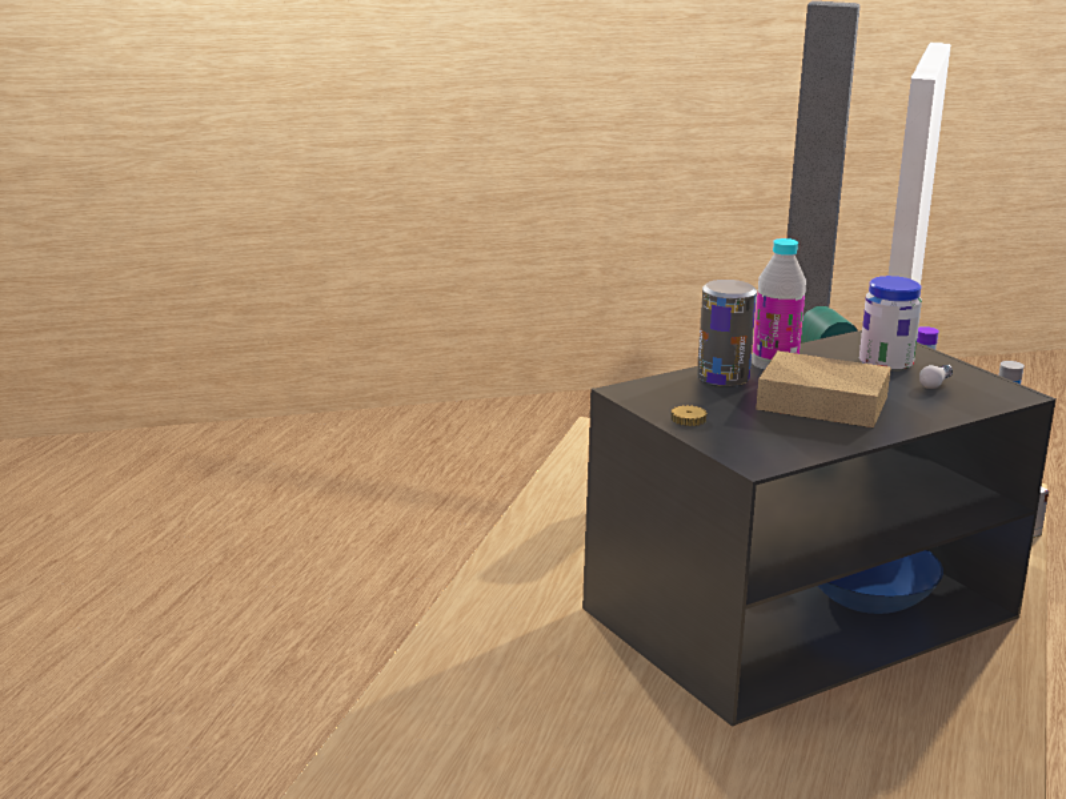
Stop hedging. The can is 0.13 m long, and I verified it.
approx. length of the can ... 0.13 m
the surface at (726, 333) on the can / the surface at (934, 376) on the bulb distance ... 0.26 m
